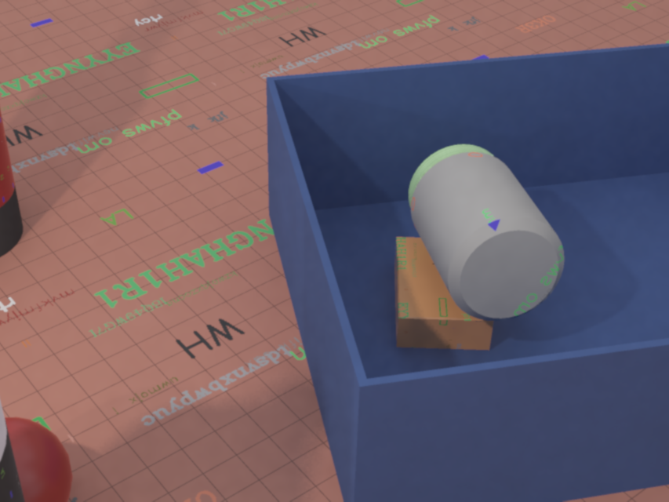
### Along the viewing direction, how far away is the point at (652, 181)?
90.6 centimeters

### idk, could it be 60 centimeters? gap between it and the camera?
90.6 centimeters

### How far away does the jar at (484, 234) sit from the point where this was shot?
67.6 centimeters

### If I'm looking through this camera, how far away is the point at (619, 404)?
61.5 centimeters

